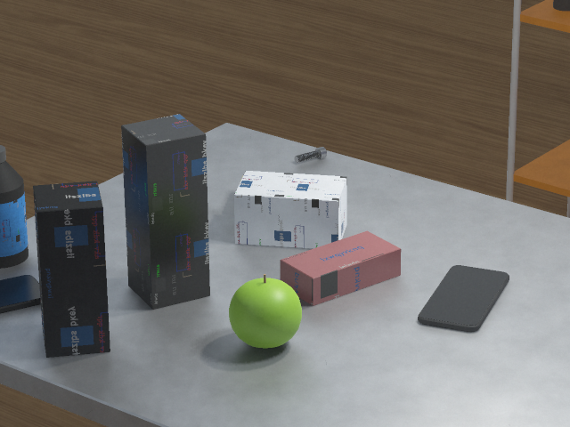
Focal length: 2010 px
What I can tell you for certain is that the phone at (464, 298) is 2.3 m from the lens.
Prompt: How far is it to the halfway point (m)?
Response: 1.15 m.

